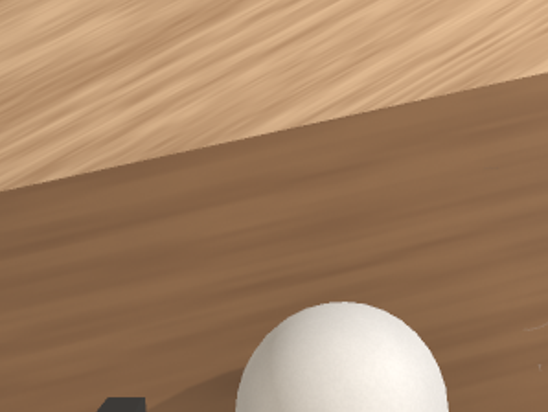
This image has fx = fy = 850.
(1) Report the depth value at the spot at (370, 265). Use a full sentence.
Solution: In camera coordinates, the spot at (370, 265) has a depth of 0.266m.
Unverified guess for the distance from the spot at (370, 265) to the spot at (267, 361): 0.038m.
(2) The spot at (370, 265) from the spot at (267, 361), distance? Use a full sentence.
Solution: The Euclidean distance from the spot at (370, 265) to the spot at (267, 361) measures 0.059m.
